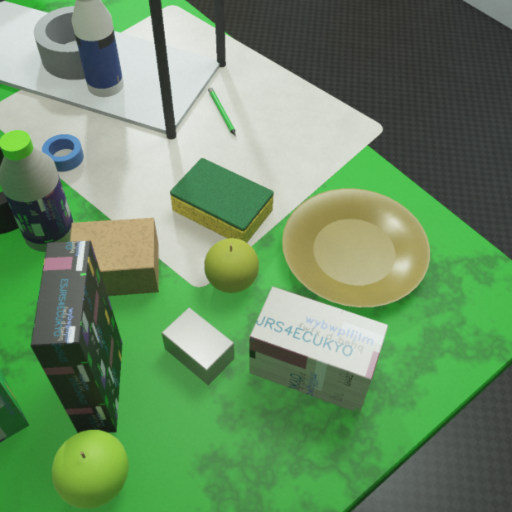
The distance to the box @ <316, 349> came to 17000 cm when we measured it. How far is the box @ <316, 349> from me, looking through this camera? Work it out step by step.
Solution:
17000 cm can't be right, so I'll go by the picture.
Actual size ≈ 11.6 cm
Edge pixels: (253, 328), (374, 369)
Size in the image = √((374 − 253)² + (369 − 328)²) = 128 px
Focal length ≈ 660 px
Distance = focal length × actual size / size in the image = 660 × 11.6 / 128 = 59.8 cm
